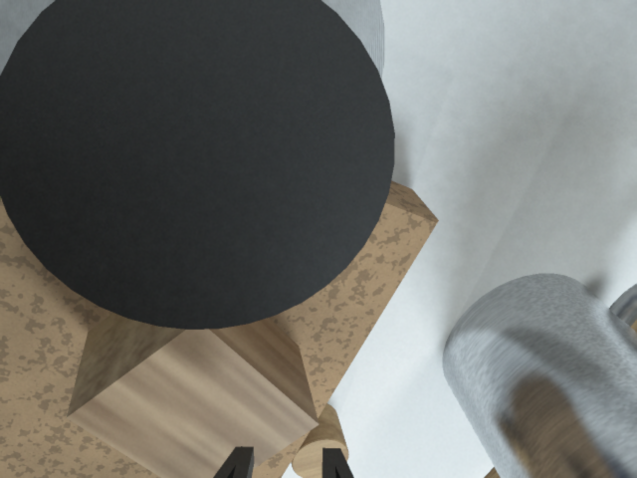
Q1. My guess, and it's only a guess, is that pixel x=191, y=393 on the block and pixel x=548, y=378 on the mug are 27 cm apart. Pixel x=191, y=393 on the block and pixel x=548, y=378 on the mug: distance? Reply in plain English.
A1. The direct distance between pixel x=191, y=393 on the block and pixel x=548, y=378 on the mug works out to 11.8 cm.

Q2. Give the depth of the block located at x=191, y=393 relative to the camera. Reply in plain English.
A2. The distance between the lens and the block located at x=191, y=393 is 14.5 cm.

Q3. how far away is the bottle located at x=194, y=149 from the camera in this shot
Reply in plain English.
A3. Seen from the camera, the bottle located at x=194, y=149 lies at a depth of 4.2 cm.

